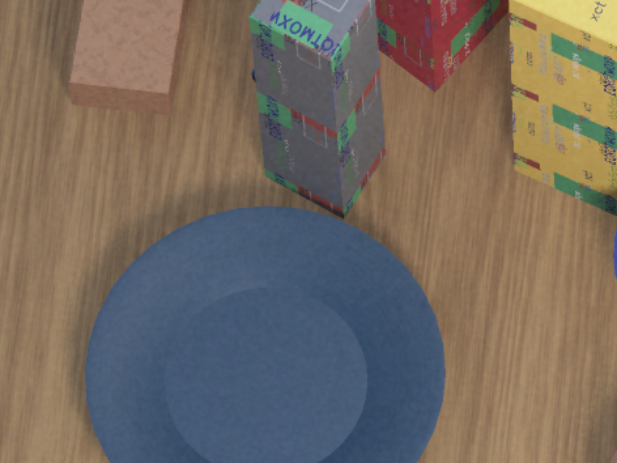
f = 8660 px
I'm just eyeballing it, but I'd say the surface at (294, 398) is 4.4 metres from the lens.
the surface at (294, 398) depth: 3.97 metres
